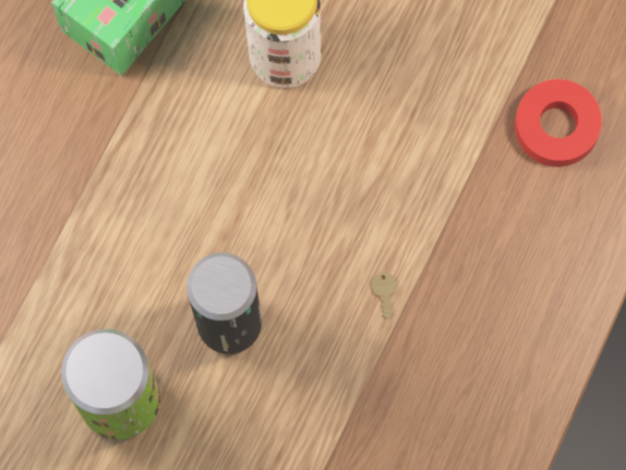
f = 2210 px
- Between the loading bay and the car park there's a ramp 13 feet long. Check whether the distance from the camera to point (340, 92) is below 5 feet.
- No
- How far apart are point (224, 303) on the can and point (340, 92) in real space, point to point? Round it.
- roughly 1 foot
